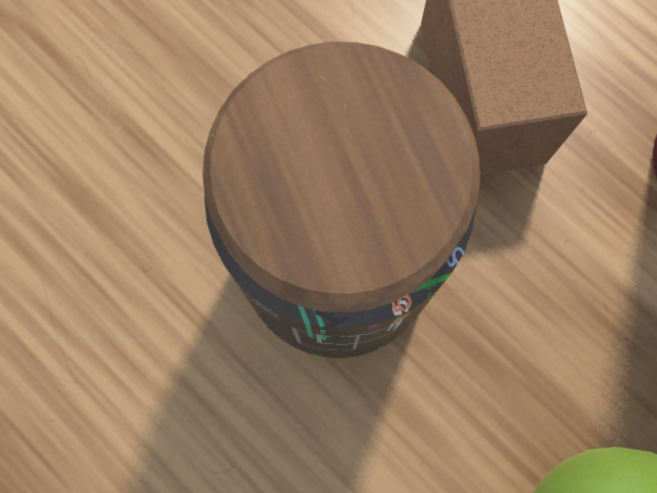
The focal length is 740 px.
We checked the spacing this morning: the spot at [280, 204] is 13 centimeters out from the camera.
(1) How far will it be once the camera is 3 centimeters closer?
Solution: 10 centimeters
